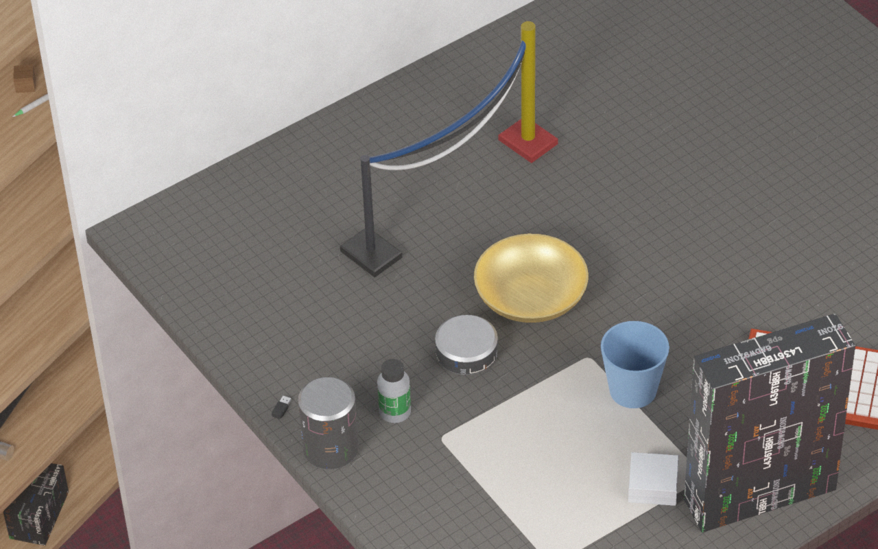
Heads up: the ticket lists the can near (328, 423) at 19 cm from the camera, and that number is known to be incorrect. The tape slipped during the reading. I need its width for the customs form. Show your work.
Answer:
Depth ≈ 353.2 cm
Endpoints: (300, 425), (356, 420)
Size in the image = √((356 - 300)² + (425 - 420)²) = 56 px
Focal length ≈ 2710 px
Actual size = depth × size in the image / focal length = 353.2 × 56 / 2710 = 7.3 cm
